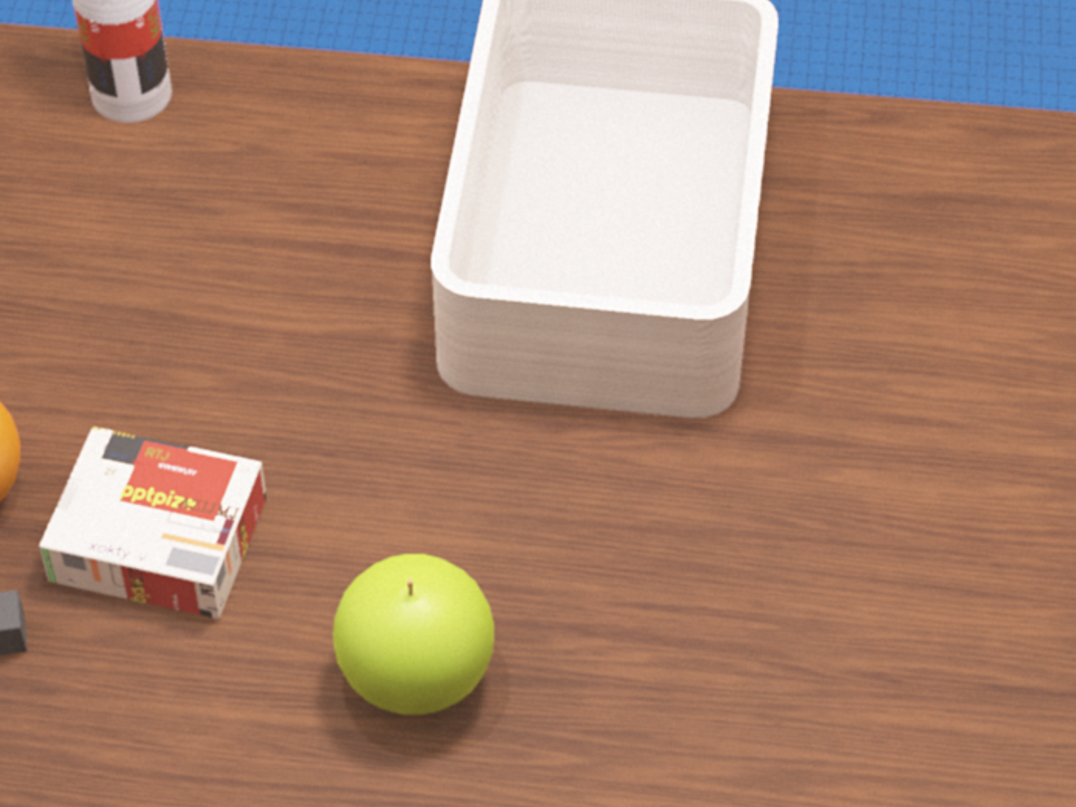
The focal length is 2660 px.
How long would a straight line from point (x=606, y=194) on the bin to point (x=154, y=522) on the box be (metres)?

It's about 0.31 metres.

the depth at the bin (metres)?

The depth is 1.37 metres.

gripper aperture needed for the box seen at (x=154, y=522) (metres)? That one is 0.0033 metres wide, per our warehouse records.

Roughly 0.09 metres. The 0.0033 metres figure must have the wrong number or unit.

